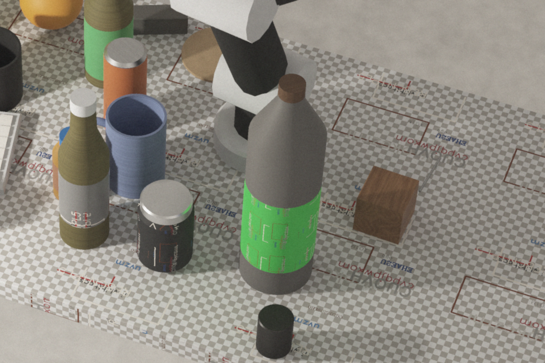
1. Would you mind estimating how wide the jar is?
Edge to edge, the jar spans 0.07 m.
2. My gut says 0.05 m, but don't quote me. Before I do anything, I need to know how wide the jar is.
The jar measures 0.07 m across.
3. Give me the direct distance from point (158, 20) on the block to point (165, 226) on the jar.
A straight line from point (158, 20) on the block to point (165, 226) on the jar would be 0.41 m long.
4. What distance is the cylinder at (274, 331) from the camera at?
The cylinder at (274, 331) sits 2.46 m from the camera.
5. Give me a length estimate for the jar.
The overall length of the jar works out to 0.11 m.
